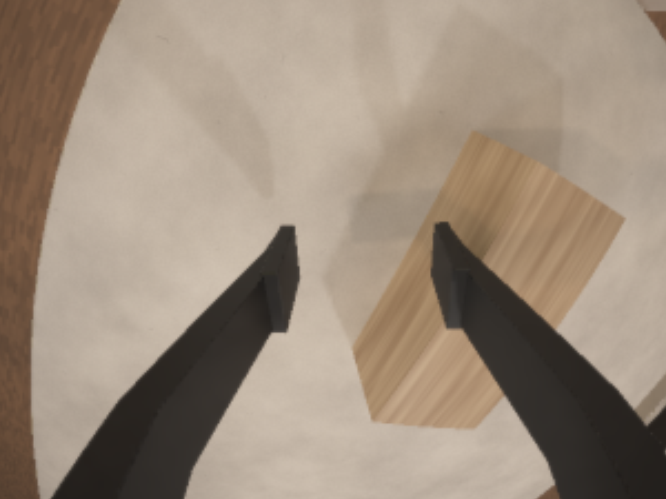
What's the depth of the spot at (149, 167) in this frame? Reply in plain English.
Depth: 14.1 cm.
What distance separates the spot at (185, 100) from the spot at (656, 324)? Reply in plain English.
roughly 35.9 cm
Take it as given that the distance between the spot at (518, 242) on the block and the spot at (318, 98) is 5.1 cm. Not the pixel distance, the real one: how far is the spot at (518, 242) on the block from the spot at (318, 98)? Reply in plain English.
The answer is 5.1 cm.
